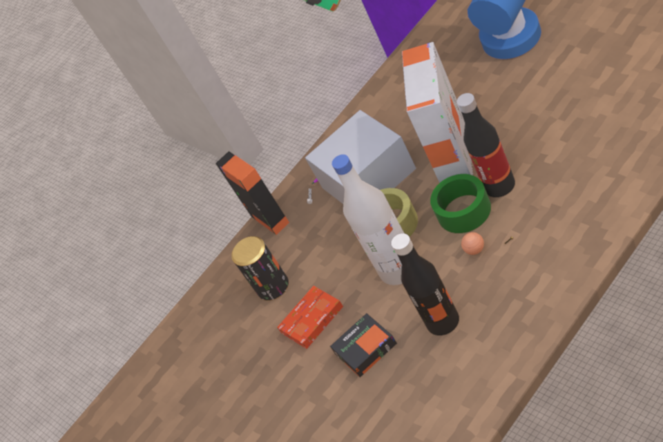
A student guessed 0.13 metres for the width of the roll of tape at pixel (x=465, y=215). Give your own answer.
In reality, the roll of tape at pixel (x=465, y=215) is 0.1 metres wide.
